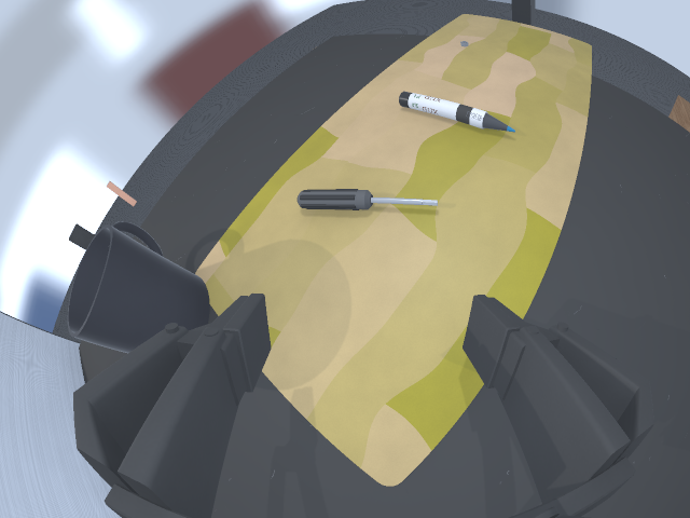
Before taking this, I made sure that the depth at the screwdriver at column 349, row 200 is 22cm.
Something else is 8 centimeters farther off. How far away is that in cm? 30 centimeters
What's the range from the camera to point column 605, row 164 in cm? 16.4 centimeters
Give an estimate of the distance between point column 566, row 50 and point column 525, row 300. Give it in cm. 45.9 centimeters
